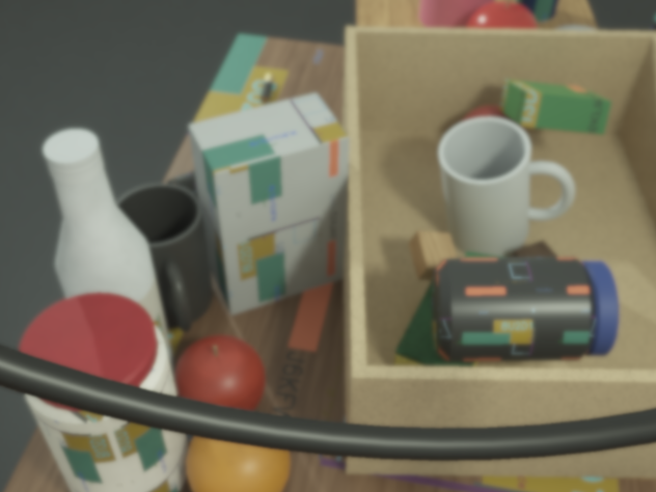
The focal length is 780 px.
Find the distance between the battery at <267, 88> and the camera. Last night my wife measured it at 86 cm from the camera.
86 cm
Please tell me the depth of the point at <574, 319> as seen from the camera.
49.7 cm
